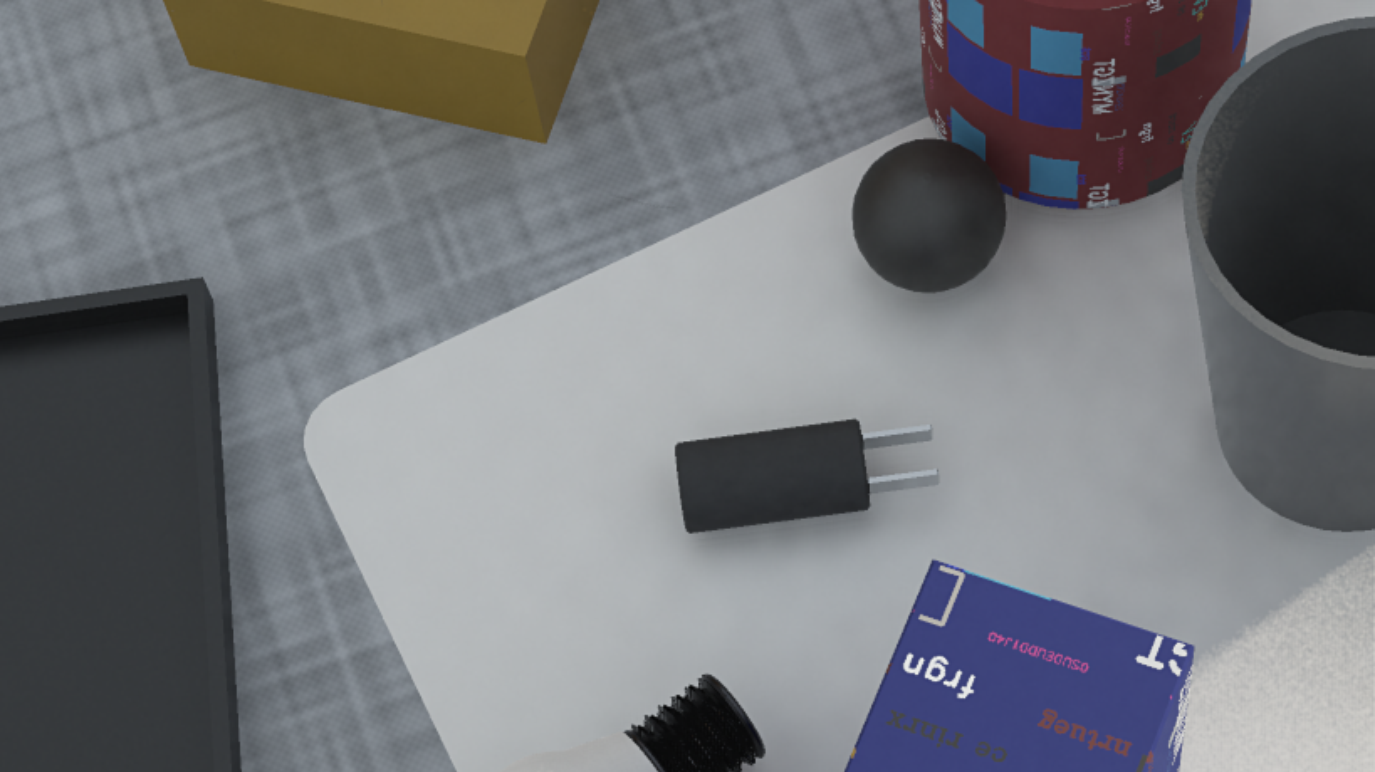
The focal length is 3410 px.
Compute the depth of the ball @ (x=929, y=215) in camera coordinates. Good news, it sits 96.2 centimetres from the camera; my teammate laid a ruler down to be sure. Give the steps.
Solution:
Distance = 96.2 cm, as given
Answer: 96.2 cm
